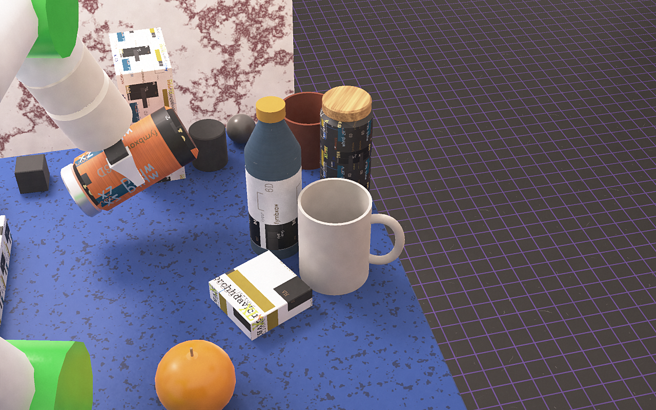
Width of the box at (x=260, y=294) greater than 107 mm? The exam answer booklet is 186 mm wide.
No.
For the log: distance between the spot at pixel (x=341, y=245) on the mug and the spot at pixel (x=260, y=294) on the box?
About 99 mm.
